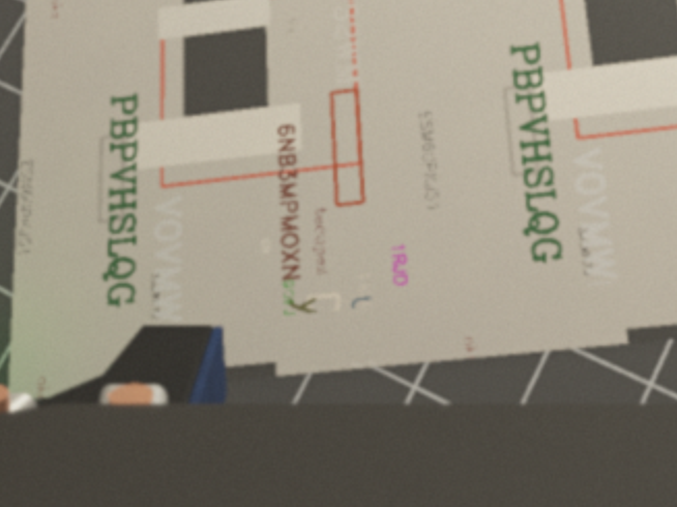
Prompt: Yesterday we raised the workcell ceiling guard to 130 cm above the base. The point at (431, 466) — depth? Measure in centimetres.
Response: Around 6.6 cm

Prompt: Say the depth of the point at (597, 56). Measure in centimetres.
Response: Around 34.6 cm

